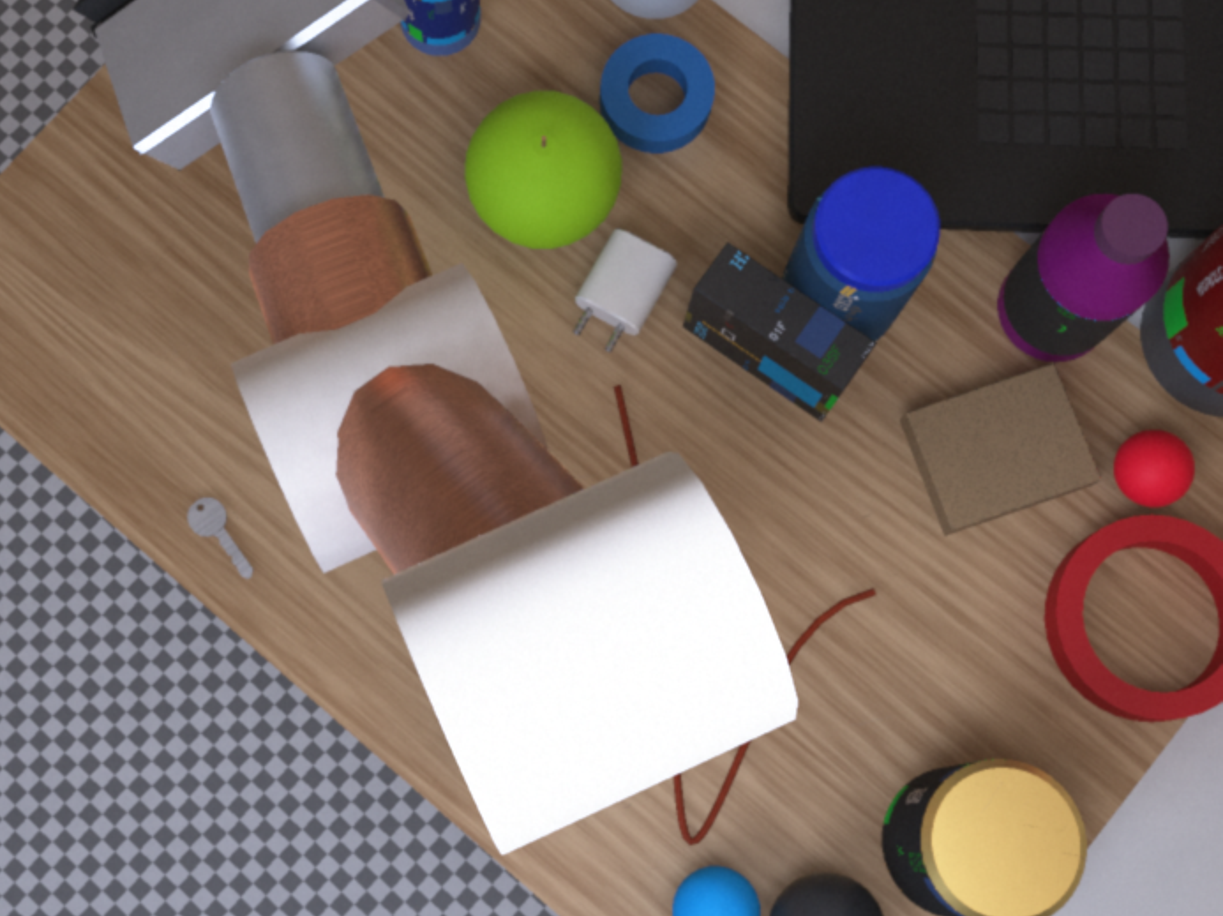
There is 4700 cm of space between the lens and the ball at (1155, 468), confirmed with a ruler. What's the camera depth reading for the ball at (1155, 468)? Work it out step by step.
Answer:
4700 cm can't be right, so I'll go by the picture.
Physical span ≈ 3.8 cm
Edges: (1114, 467), (1193, 467)
Apparent span = 1193 − 1114 = 79 px
Focal length ≈ 1940 px
Distance = focal length × physical span / apparent span = 1940 × 3.8 / 79 = 93.3 cm
